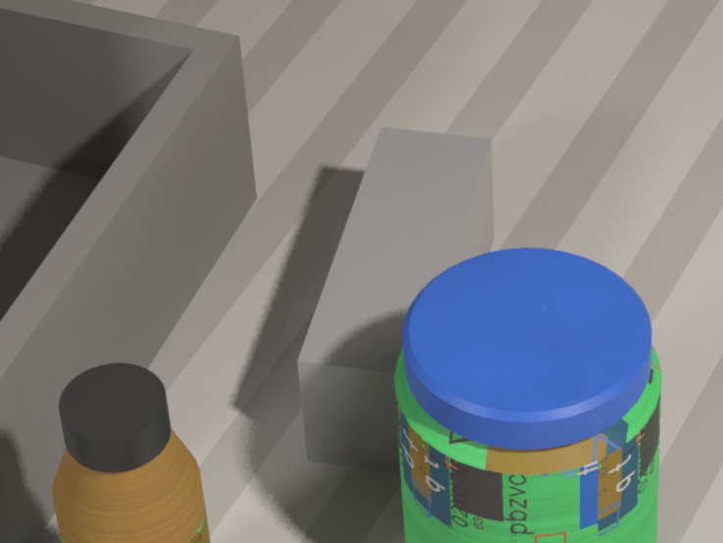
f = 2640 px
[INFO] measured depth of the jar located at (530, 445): 743 mm.
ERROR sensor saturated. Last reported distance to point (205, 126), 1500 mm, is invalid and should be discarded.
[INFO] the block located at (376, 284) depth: 861 mm.
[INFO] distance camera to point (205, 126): 905 mm.
